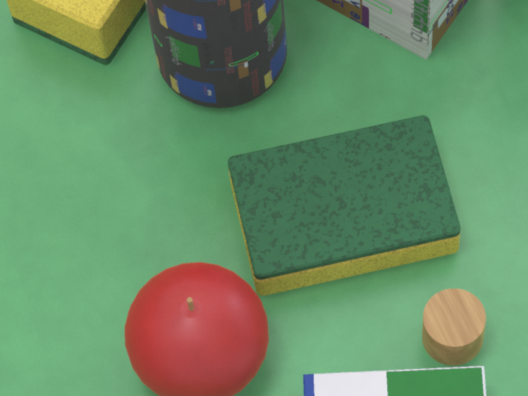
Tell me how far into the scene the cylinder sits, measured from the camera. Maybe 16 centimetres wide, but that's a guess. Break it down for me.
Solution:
Real span ≈ 3.0 cm
Opposite edges: (422, 327), (484, 327)
Apparent span = 484 - 422 = 62 px
Focal length ≈ 2020 px
Distance from the camera = focal length × real span / apparent span = 2020 × 3.0 / 62 = 97.7 cm
